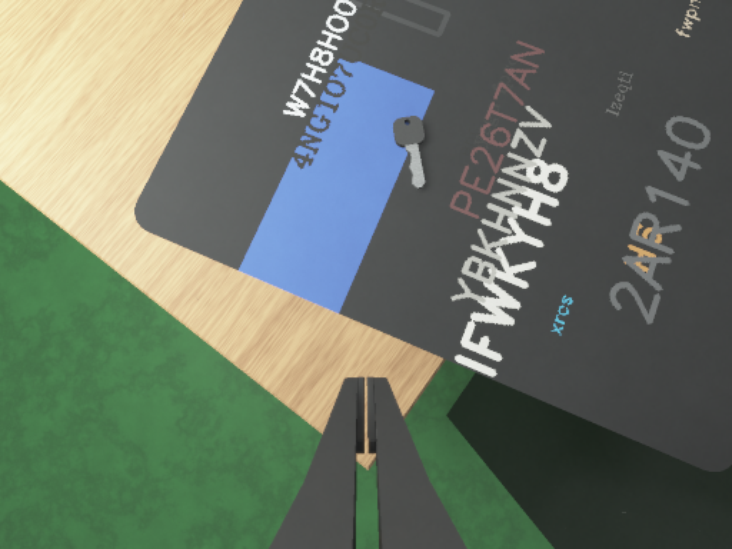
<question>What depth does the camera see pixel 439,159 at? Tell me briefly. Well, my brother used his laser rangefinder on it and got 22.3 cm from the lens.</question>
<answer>Pixel 439,159 sits 22.3 cm from the camera.</answer>
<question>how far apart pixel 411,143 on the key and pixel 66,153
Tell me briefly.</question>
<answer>The 3D distance between pixel 411,143 on the key and pixel 66,153 comes to 23 cm.</answer>
